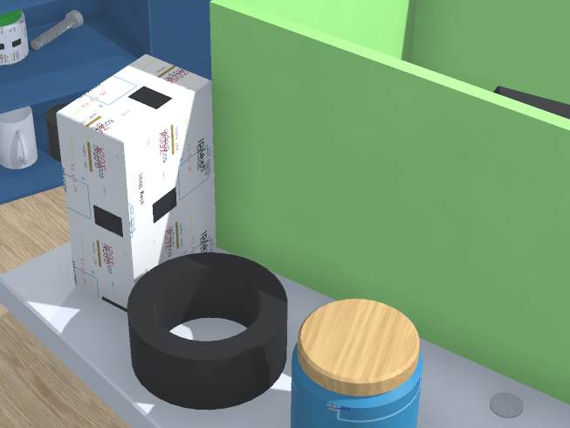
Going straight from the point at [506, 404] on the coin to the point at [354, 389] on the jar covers 16 centimeters.
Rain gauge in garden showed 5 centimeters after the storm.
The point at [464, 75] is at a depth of 123 centimeters.
